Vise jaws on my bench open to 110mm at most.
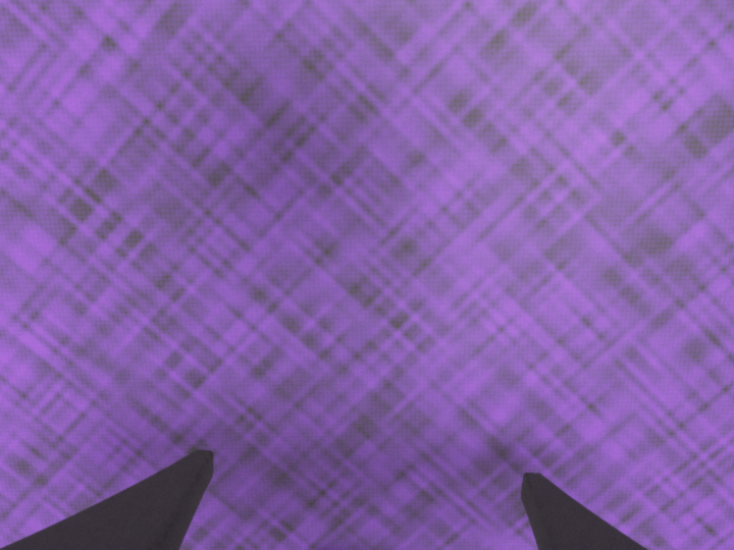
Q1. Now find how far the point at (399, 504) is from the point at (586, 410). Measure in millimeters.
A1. 51mm

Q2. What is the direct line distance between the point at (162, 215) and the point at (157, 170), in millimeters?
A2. 10mm

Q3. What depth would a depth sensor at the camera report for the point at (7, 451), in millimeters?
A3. 157mm

